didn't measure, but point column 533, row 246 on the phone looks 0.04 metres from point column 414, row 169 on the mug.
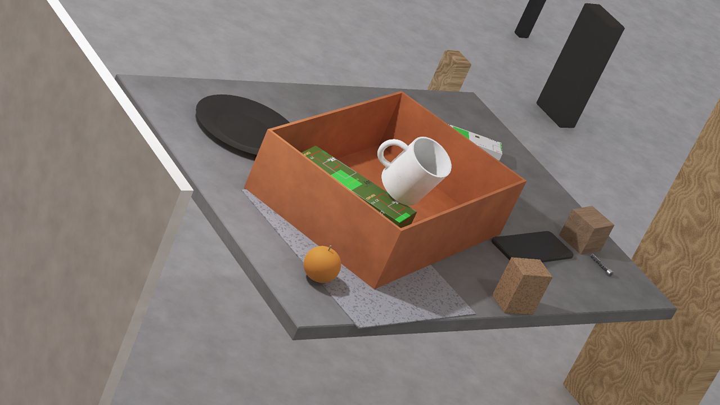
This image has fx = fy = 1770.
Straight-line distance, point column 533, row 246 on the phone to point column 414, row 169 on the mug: 0.36 metres.
